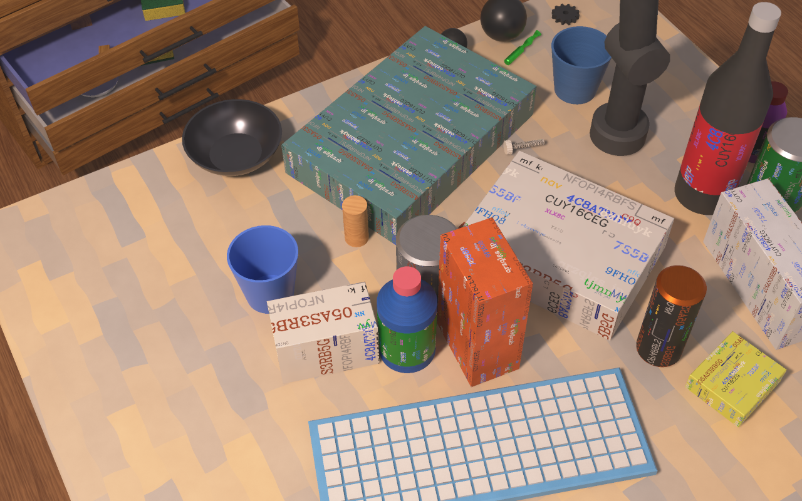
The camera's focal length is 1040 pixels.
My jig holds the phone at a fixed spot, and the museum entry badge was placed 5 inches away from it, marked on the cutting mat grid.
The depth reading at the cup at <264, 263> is 50 inches.
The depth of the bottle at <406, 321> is 44 inches.
